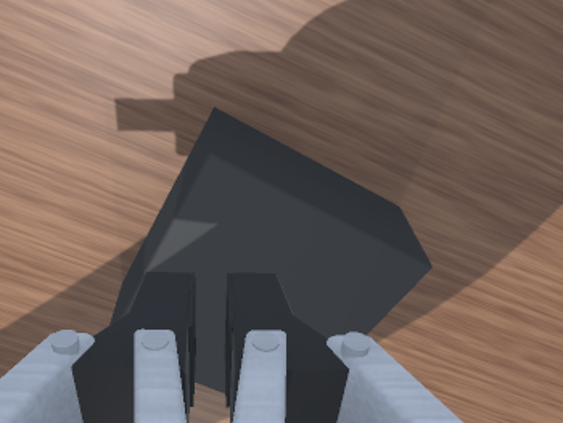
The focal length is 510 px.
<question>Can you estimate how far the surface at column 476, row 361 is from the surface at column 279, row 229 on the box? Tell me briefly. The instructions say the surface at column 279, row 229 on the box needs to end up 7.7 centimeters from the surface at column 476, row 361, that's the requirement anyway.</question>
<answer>Around 17.7 centimeters, point to point.</answer>
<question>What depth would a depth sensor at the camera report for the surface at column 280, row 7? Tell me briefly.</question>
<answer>It's 20.3 centimeters away.</answer>
